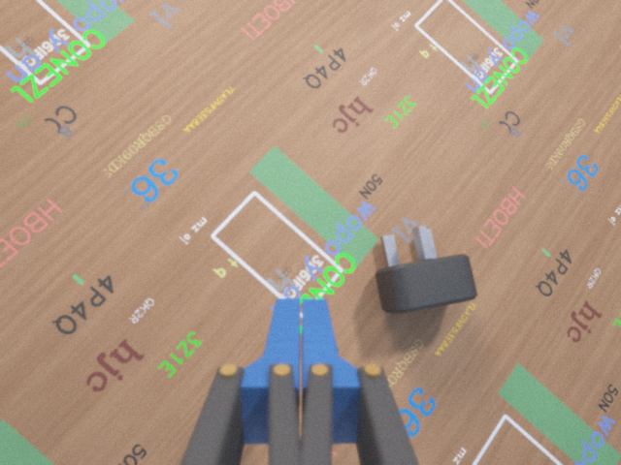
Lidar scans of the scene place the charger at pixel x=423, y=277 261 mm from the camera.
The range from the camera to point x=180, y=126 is 296 mm.
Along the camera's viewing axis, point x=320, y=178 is 307 mm out.
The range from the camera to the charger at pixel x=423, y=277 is 261 mm.
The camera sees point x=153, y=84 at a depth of 299 mm.
